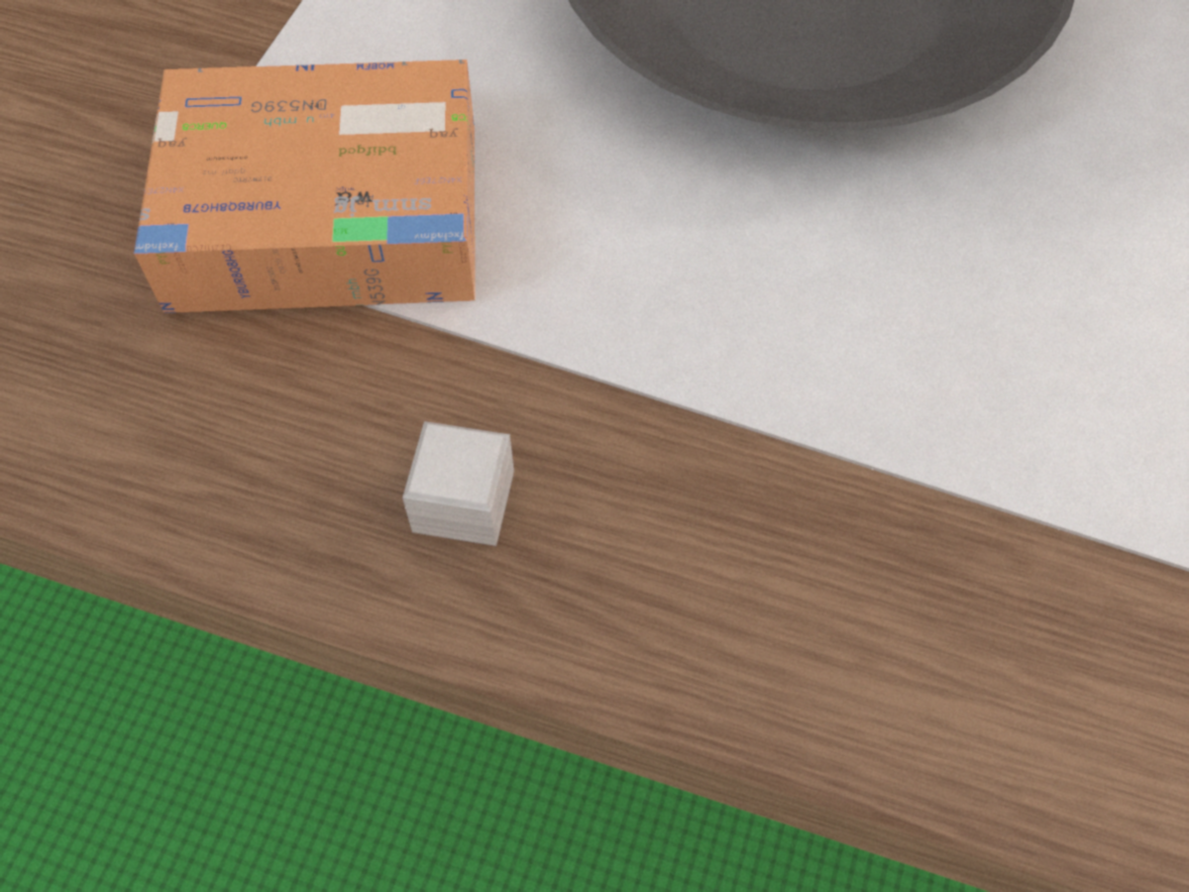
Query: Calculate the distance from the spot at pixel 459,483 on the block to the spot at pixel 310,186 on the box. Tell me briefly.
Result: Looks like 9.6 centimetres.
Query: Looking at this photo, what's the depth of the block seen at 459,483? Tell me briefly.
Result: Approximately 30.1 centimetres.
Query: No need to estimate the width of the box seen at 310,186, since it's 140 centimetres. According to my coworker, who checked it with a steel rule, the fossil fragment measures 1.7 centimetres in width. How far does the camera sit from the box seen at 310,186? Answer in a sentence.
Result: That's 33.6 centimetres.
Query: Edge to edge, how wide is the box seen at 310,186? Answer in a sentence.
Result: 140 centimetres can't be right. It looks like about 8.7 centimetres.
